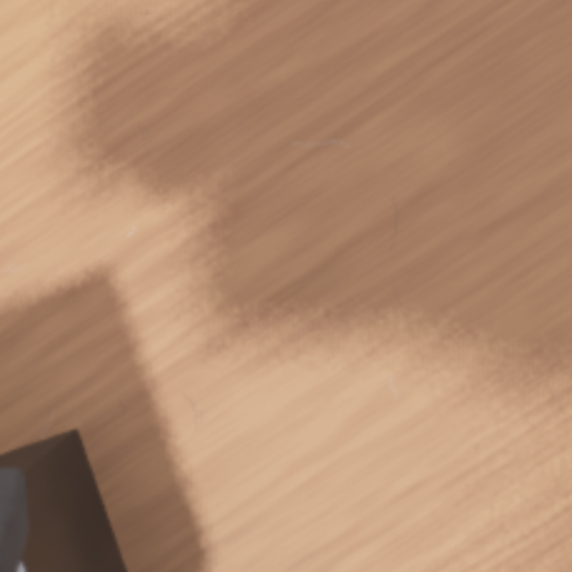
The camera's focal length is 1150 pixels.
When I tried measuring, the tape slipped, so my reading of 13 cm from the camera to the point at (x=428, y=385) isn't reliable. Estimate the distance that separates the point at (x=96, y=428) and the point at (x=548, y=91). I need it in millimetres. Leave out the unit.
87
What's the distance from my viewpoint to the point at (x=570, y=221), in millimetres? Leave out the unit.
177
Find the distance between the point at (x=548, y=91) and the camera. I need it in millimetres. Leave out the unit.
176
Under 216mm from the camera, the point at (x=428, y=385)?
yes
